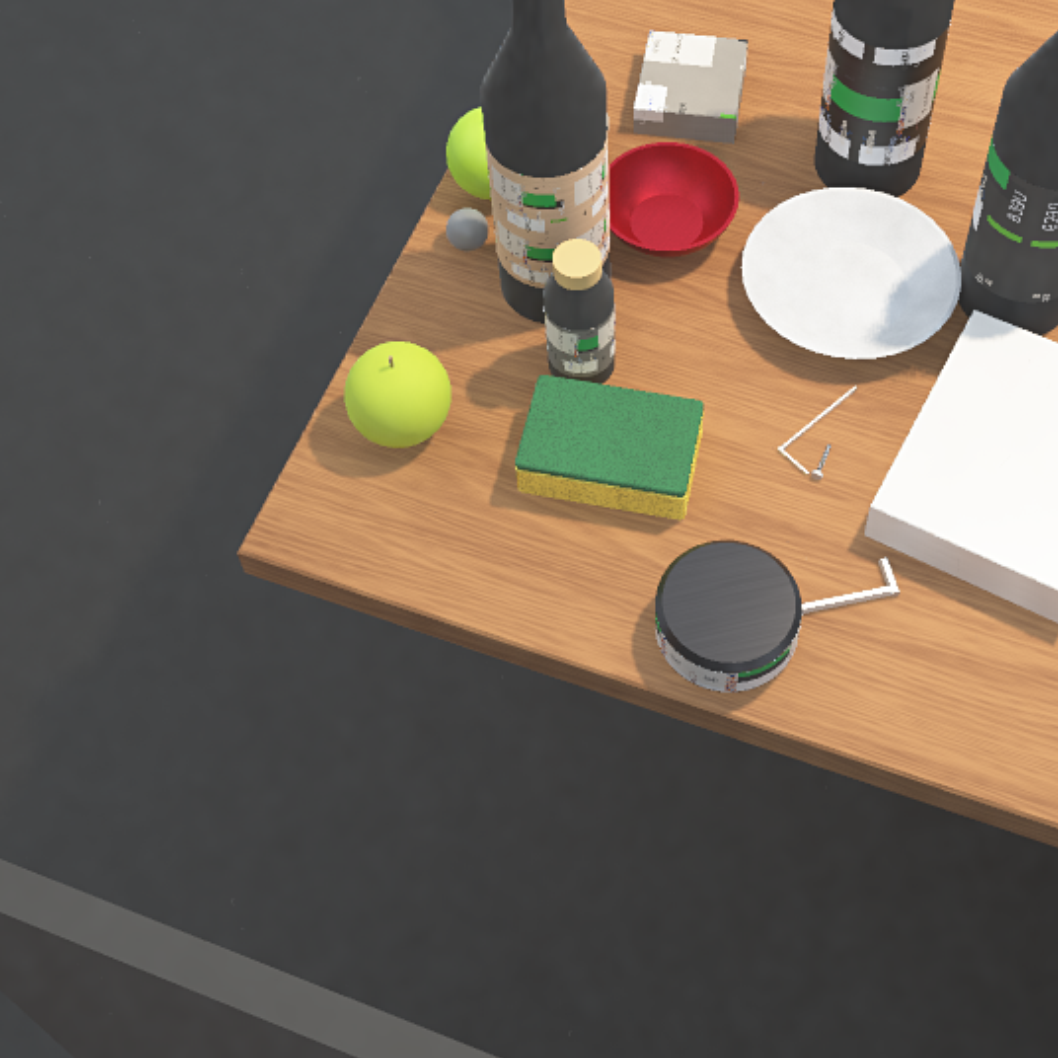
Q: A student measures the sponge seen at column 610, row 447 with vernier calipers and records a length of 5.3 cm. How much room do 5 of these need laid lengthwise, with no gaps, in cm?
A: It works out to 26.5 cm.
